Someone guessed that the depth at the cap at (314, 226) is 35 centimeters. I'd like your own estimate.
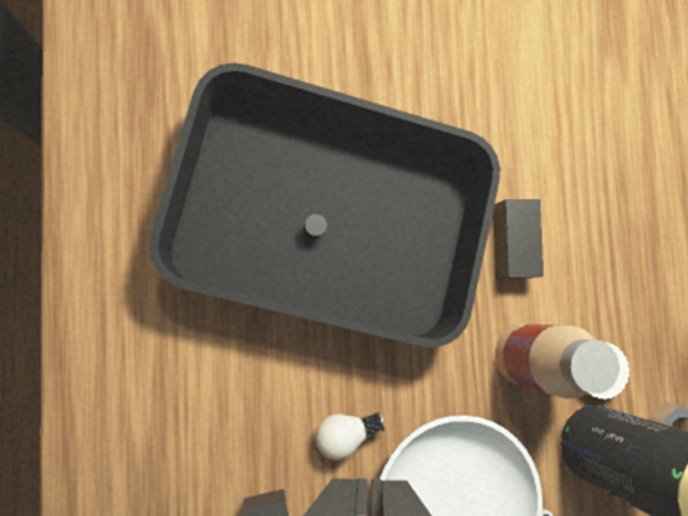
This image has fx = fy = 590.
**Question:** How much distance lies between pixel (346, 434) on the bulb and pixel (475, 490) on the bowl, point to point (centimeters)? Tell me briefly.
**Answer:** Close to 10.5 centimeters.

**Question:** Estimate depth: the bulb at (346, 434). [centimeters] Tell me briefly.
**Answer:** About 37.8 centimeters from the camera.

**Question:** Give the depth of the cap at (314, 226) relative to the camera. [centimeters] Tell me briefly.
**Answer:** 39.2 centimeters from the camera.

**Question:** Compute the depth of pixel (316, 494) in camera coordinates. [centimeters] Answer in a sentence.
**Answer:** It's about 39.9 centimeters away.

